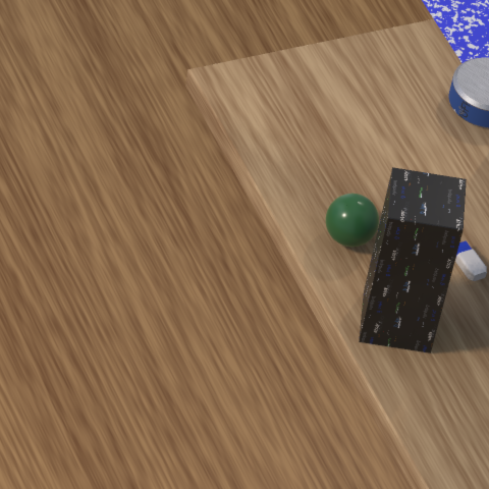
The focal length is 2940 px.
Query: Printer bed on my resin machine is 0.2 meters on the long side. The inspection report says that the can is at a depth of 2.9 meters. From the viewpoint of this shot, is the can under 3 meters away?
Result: Yes
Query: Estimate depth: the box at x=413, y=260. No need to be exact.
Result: 2.6 meters
